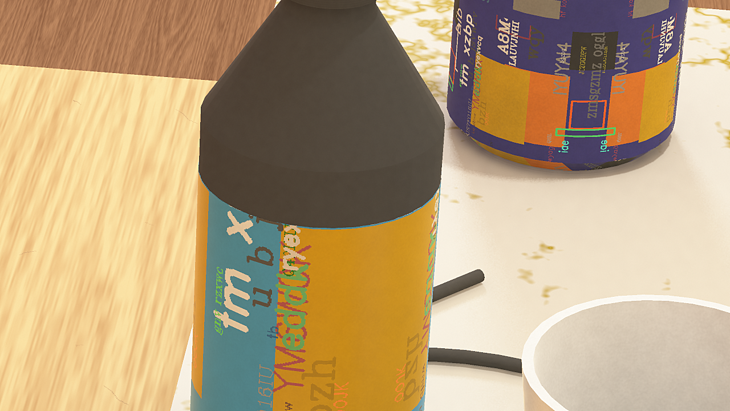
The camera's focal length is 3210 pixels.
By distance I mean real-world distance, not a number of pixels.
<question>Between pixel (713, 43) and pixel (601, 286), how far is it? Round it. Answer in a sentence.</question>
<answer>From pixel (601, 286) to pixel (713, 43) it is 0.2 m.</answer>
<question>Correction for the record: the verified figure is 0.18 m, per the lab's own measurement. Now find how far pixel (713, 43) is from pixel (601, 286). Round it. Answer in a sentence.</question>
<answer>In the real scene, pixel (601, 286) and pixel (713, 43) are separated by 0.18 m, point to point.</answer>
